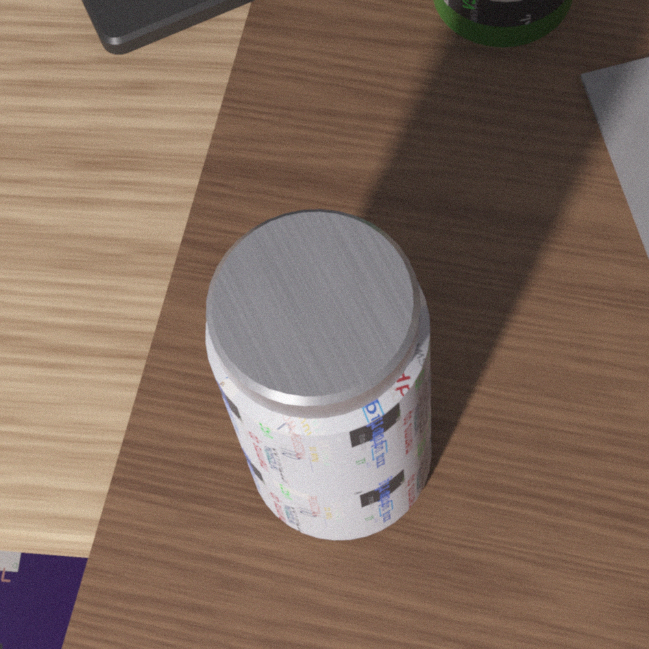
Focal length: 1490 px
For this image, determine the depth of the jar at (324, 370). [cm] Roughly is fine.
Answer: roughly 42 centimetres
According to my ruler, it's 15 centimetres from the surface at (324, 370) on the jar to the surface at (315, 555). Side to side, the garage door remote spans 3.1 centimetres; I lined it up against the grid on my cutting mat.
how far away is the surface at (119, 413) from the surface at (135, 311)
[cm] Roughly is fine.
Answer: roughly 4 centimetres
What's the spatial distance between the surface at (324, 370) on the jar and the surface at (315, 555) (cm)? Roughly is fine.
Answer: 15 centimetres
